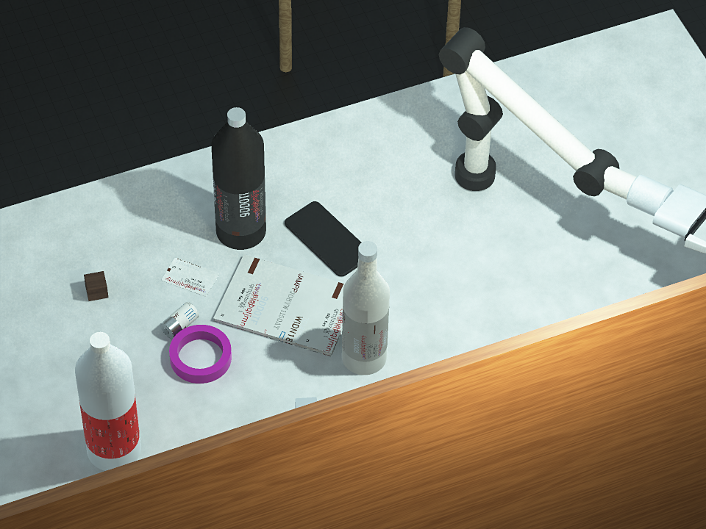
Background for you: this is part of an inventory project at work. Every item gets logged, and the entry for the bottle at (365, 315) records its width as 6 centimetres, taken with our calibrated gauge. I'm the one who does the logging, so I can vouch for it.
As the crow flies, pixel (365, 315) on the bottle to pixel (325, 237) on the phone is 27 centimetres.
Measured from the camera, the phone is 320 centimetres away.
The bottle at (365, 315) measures 6 centimetres across.
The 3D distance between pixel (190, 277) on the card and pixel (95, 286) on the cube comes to 14 centimetres.
